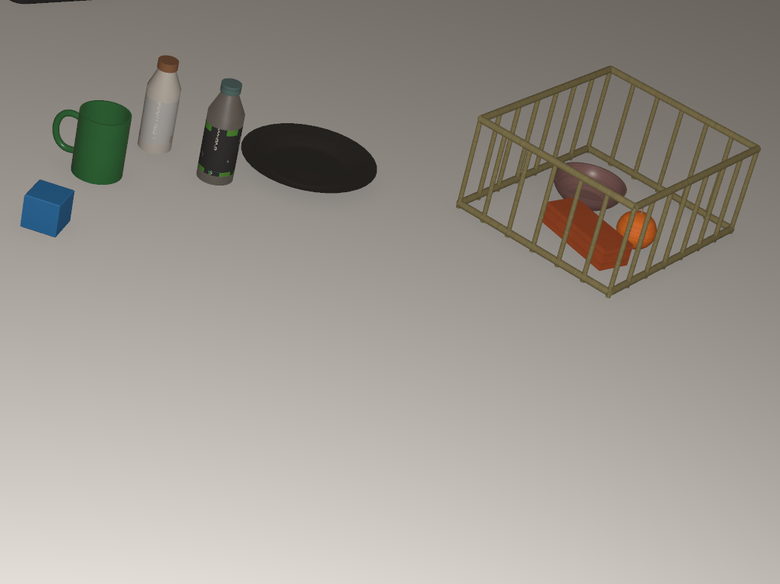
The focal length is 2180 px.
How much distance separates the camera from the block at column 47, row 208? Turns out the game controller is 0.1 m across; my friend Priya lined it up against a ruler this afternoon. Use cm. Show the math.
Physical size ≈ 6.5 cm
Opposite edges: (24, 201), (70, 215)
Size in the image = √((70 - 24)² + (215 - 201)²) = 48 px
Depth = focal length · physical size / size in the image = 2180 · 6.5 / 48 = 295.2 cm
